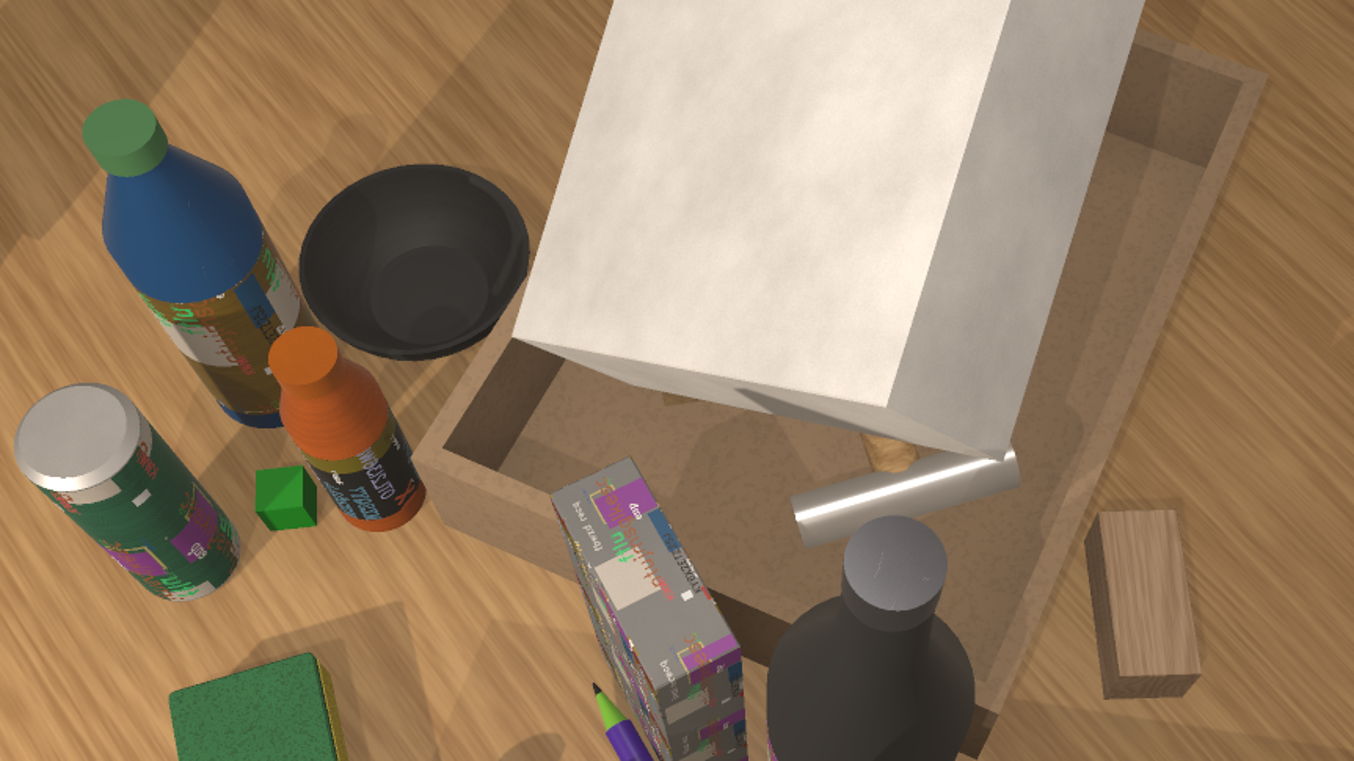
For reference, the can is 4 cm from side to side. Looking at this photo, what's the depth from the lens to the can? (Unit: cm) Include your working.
Physical span ≈ 4.0 cm (as stated)
Edge pixels: (88, 534), (171, 451)
Span in the image = √((171 − 88)² + (534 − 451)²) = 117 px
Focal length ≈ 1420 px
Distance from the camera = focal length × physical span ÷ span in the image = 1420 × 4.0 ÷ 117 = 48.5 cm
